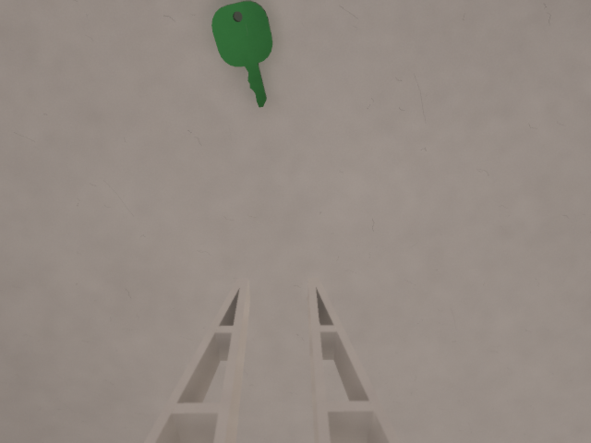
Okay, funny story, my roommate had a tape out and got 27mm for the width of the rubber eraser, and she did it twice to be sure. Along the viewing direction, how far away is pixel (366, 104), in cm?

18.2 cm

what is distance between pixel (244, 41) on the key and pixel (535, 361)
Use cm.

32.4 cm

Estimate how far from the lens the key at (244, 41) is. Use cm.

16.2 cm

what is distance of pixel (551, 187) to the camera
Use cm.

21 cm

